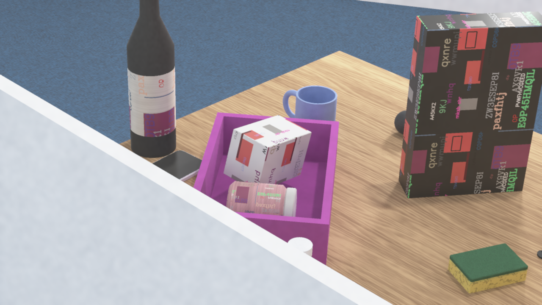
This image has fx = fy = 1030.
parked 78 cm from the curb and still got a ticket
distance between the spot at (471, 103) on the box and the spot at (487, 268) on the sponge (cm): 26.6
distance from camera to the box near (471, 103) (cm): 154.4
